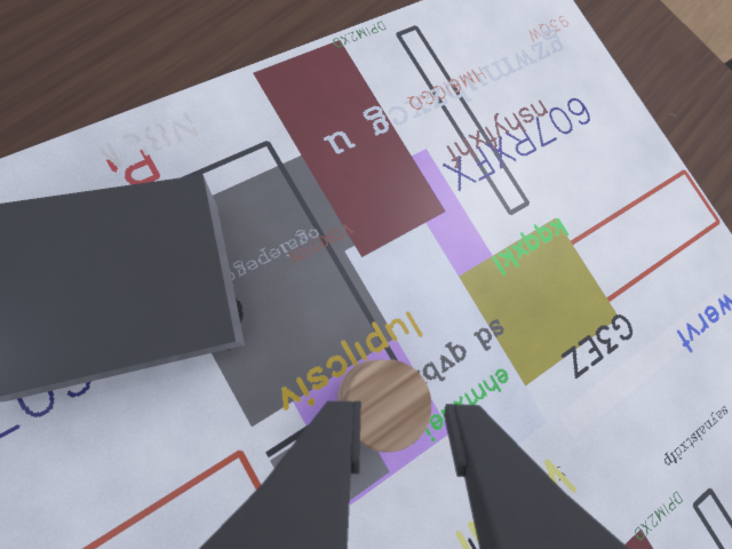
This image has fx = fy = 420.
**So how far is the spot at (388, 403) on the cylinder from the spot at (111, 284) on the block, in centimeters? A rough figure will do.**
Close to 10 cm.

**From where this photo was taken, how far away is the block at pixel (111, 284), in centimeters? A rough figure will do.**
14 cm, roughly.

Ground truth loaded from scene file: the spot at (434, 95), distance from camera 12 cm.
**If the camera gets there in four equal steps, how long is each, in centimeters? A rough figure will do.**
That would be 3 cm.

